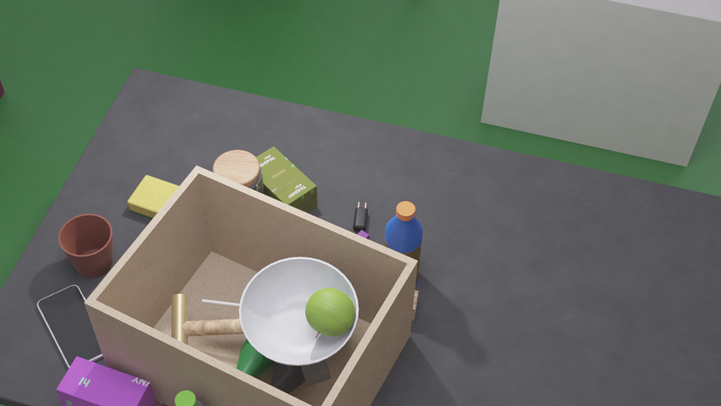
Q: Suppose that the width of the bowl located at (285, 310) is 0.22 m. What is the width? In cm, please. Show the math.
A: True span = 22.0 cm (given)
There's nothing to calculate: the width is 22.0 cm.
